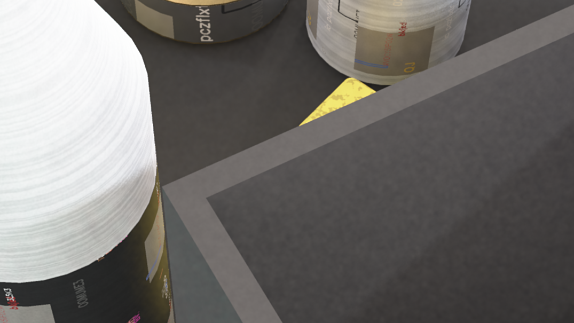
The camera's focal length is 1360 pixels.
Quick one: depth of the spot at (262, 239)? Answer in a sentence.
The spot at (262, 239) sits about 0.343 m away.

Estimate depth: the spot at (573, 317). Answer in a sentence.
The camera is 0.522 m from the spot at (573, 317).

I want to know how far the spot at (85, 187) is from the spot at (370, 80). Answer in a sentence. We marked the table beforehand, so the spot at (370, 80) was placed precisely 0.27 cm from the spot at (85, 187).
It looks closer to 0.265 m, so I'd double-check that 0.27 cm.

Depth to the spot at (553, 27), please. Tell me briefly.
0.344 m or so.

